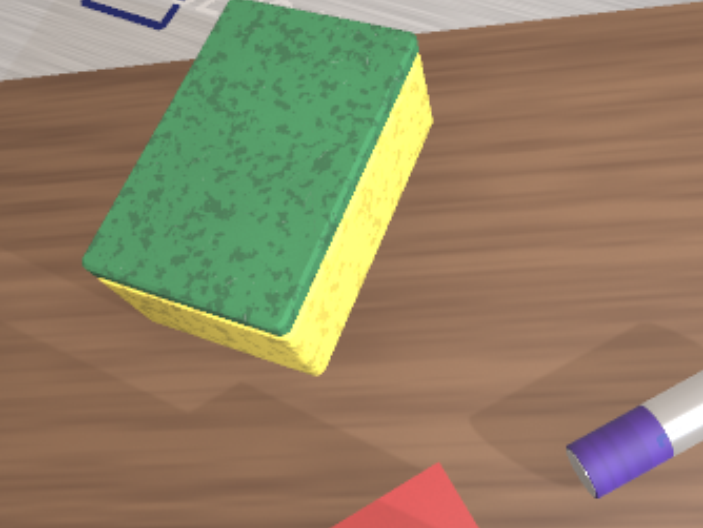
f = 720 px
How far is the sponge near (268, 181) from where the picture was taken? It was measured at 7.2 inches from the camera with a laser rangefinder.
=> 7.2 inches
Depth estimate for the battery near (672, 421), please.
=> approx. 6.1 inches
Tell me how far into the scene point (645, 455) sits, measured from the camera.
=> approx. 6.1 inches
